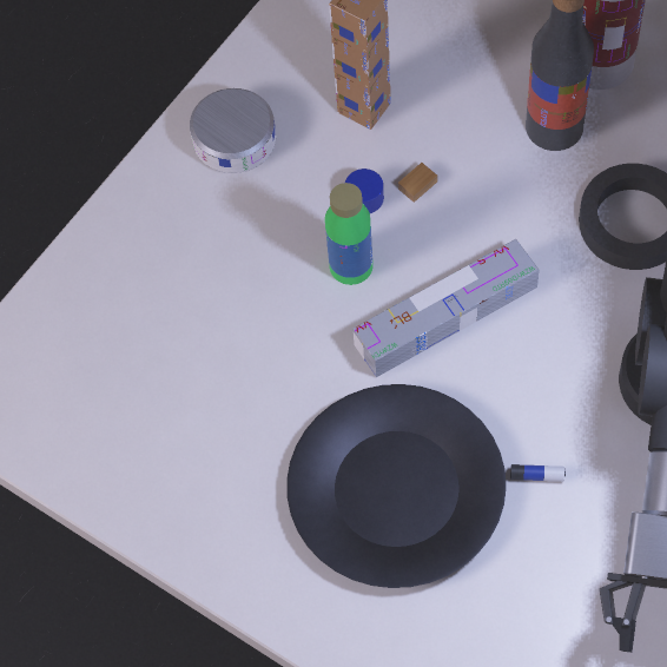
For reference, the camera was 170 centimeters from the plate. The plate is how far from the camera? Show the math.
Distance from the camera = 170.0 cm (your figure)
There's nothing to calculate: the depth is 170.0 cm.
